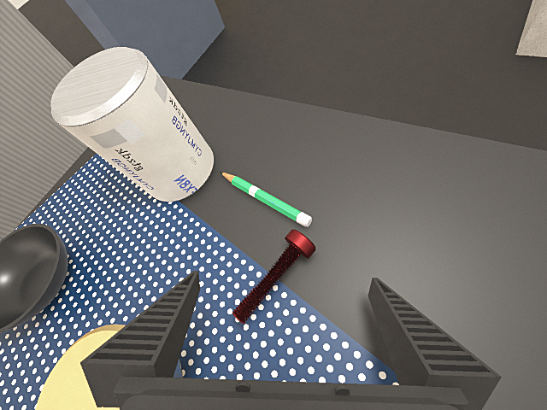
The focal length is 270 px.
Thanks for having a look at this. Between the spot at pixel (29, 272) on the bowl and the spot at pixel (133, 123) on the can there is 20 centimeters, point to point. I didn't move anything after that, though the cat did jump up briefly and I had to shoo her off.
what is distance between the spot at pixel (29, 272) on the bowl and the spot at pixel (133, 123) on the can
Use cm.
20
